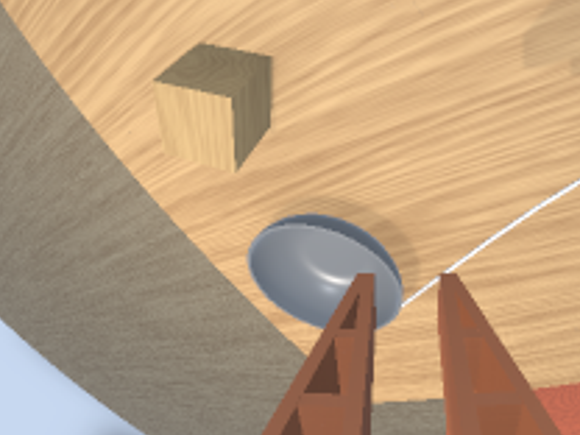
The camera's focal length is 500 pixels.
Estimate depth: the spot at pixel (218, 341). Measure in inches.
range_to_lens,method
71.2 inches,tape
71.2 inches
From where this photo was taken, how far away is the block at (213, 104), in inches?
about 8.6 inches
